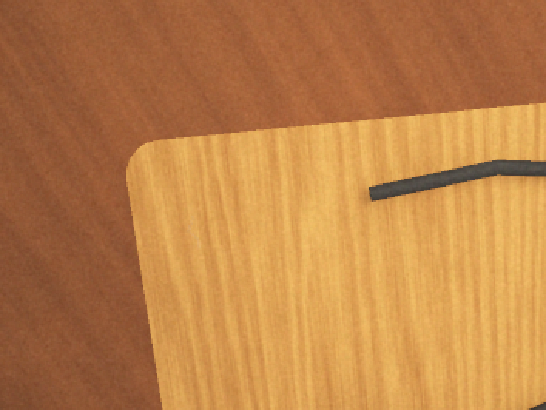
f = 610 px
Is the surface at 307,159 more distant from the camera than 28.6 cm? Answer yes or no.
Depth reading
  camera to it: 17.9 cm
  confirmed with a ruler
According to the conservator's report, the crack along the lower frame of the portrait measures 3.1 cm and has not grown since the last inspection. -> No
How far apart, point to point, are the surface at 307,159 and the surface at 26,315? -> I get 10 cm.
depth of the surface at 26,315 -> The depth is 19.3 cm.
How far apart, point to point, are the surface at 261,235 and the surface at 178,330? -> 4 cm
